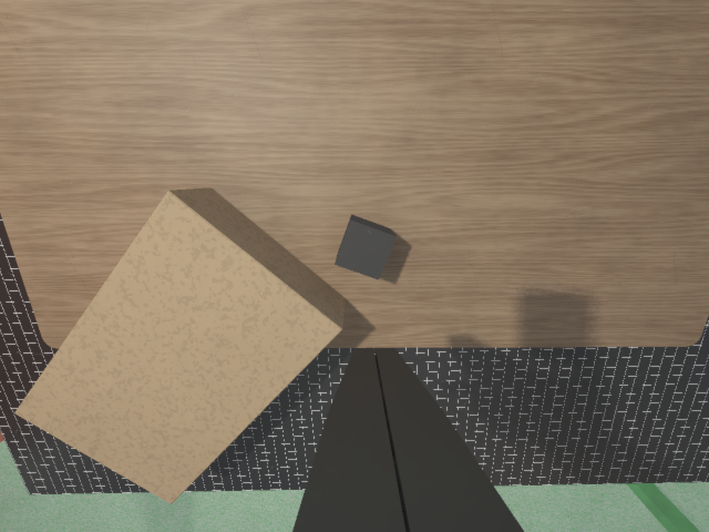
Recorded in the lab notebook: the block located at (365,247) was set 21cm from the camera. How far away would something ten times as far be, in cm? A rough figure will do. 210
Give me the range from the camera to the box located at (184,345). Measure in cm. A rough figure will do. 21
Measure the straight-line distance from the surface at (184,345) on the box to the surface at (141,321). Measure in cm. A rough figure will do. 3
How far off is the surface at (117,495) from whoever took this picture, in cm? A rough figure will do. 123
